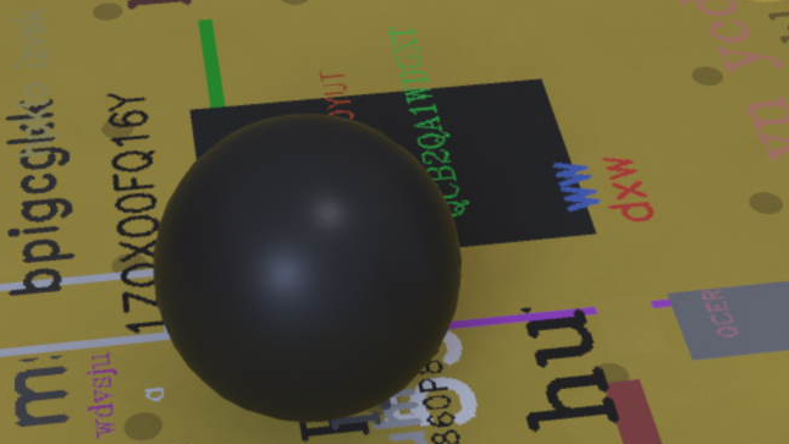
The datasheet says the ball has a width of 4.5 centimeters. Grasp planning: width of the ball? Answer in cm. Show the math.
Real size: about 4.5 cm (from the question)
Answer: 4.5 cm
